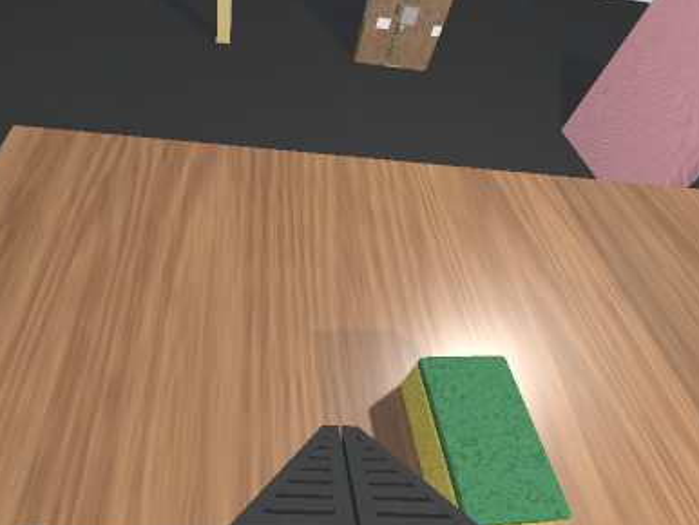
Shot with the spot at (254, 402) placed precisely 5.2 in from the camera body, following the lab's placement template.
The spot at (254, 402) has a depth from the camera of 5.2 in.
